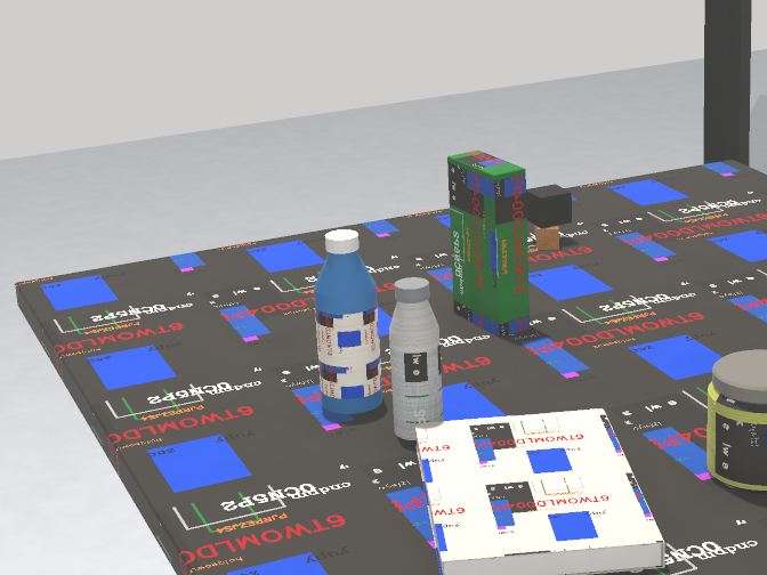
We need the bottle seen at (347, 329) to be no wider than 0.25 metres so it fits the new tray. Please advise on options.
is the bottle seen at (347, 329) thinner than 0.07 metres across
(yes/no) Yes.
